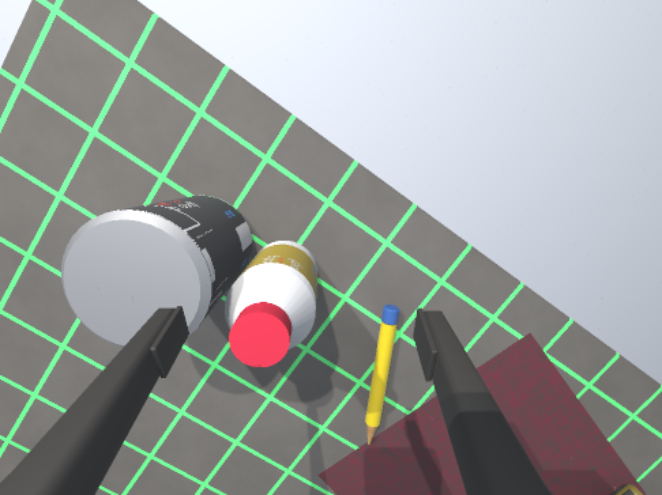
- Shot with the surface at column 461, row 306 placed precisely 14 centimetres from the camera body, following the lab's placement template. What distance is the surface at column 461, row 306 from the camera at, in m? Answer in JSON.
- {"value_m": 0.14}
